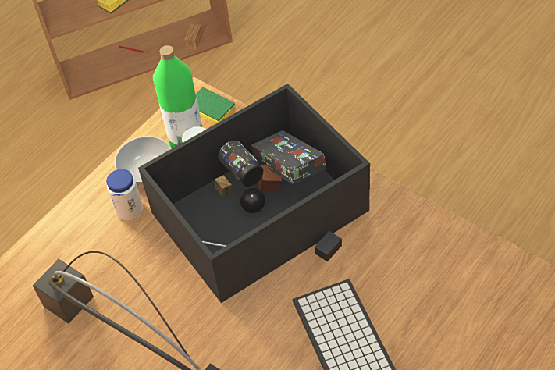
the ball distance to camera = 203cm
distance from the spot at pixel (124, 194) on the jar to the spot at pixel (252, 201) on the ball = 29cm
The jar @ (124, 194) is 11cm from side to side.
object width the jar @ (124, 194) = 11cm
